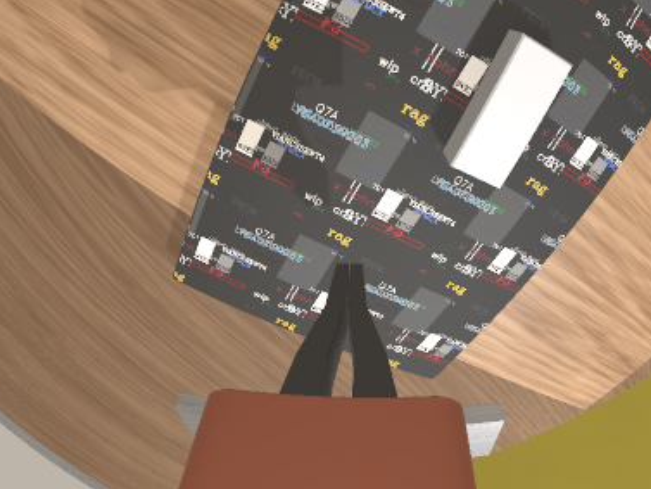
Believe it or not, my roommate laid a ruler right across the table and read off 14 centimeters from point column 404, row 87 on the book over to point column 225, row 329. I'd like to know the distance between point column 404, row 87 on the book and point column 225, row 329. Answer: 14 centimeters.
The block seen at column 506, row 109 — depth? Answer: 9.9 centimeters.
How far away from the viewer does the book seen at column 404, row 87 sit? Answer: 11.2 centimeters.
